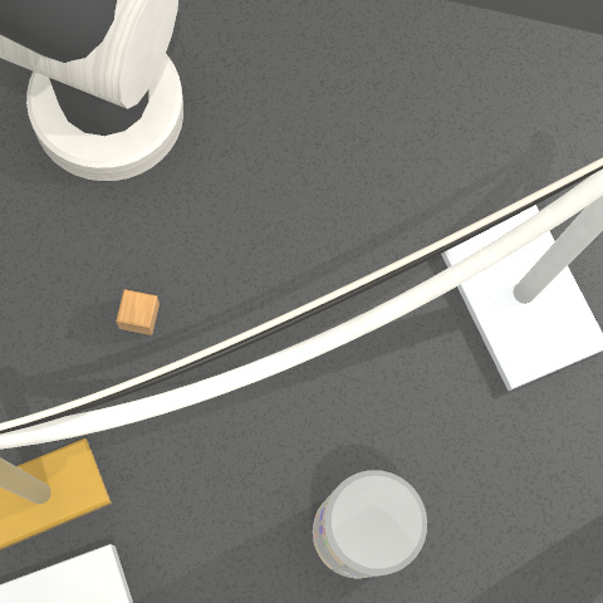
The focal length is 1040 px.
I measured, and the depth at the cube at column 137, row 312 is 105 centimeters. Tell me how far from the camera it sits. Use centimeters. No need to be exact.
105
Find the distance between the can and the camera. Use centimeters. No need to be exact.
87
